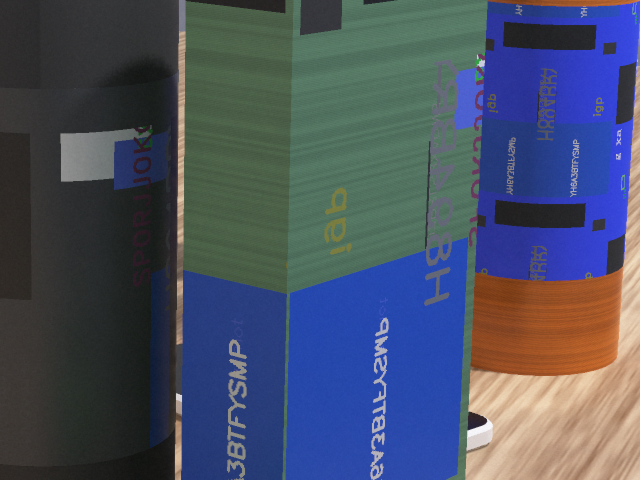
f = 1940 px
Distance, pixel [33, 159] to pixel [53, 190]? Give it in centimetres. about 1 centimetre
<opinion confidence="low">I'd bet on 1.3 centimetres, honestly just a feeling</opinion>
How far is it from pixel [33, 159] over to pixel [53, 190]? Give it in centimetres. about 1 centimetre
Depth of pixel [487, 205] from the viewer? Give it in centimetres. about 77.6 centimetres
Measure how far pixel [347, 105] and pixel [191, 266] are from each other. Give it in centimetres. about 6.3 centimetres
